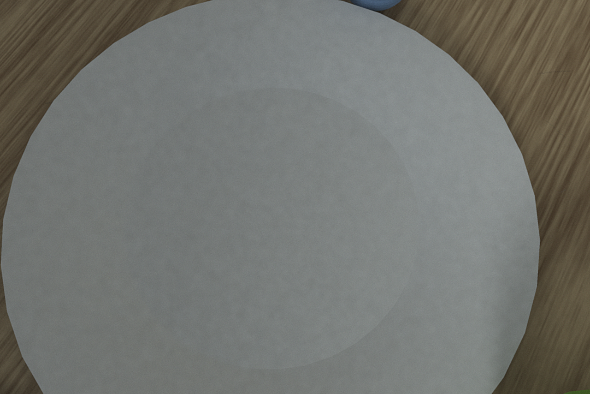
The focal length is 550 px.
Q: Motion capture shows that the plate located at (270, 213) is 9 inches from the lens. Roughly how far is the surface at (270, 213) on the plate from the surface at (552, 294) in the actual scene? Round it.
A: I get 5 inches.
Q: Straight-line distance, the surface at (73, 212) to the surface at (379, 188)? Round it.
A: 5 inches
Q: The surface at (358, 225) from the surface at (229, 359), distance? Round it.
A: It comes to 3 inches.
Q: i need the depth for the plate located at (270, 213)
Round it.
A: It's 9 inches away.
